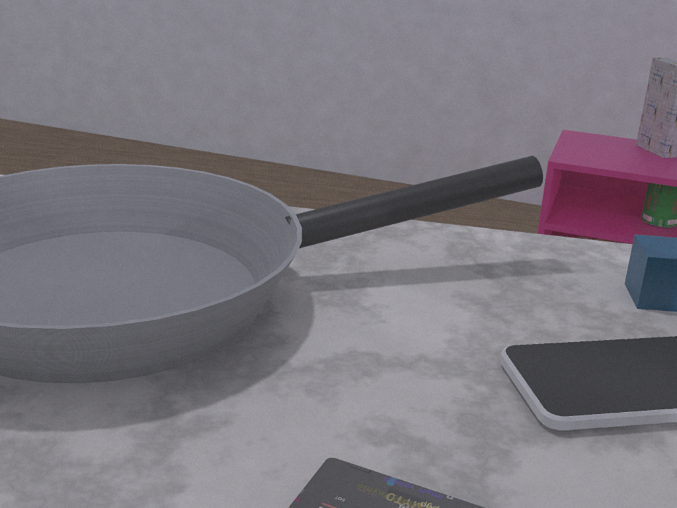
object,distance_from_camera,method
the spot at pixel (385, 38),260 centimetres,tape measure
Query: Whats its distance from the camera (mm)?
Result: 2600mm
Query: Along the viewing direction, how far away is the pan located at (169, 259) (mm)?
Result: approximately 436mm
